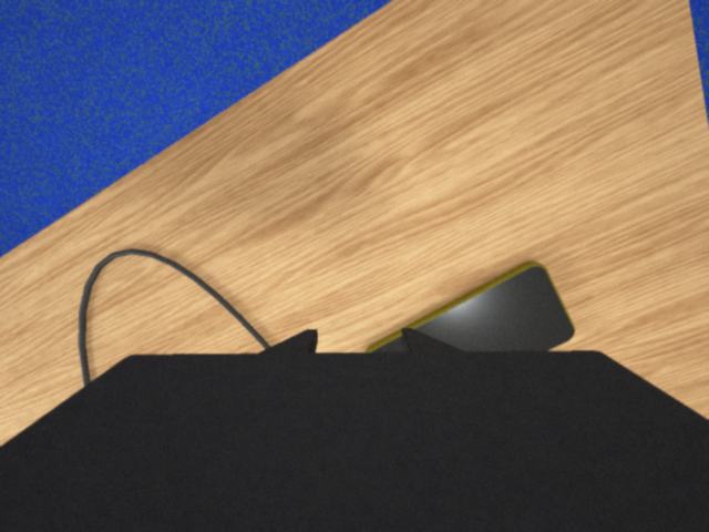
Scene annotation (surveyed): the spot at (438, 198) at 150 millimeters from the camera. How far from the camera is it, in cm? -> 15
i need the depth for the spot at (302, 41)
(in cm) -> 62.9
